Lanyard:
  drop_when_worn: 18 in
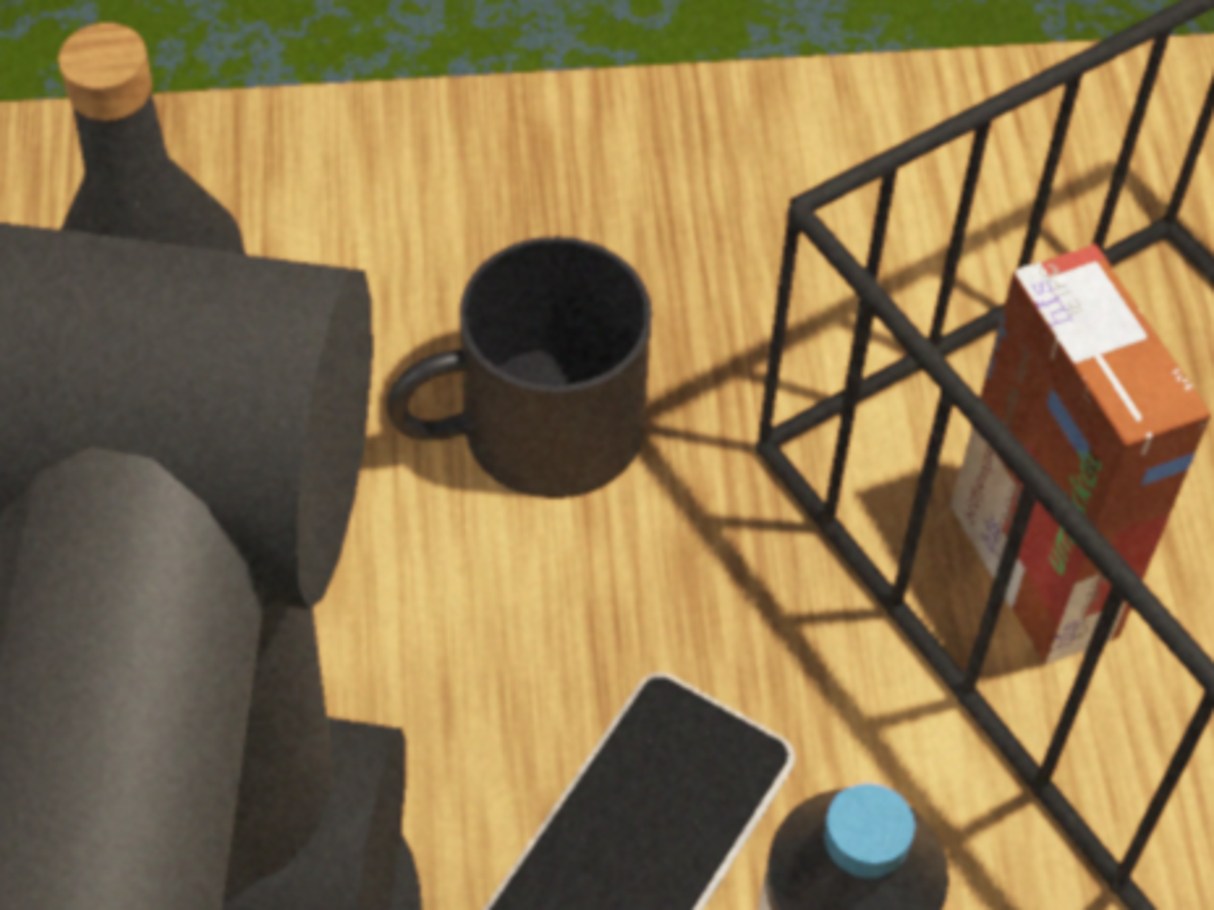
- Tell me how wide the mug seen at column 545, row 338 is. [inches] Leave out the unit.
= 3.6
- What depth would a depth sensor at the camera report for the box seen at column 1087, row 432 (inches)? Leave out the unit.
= 35.8
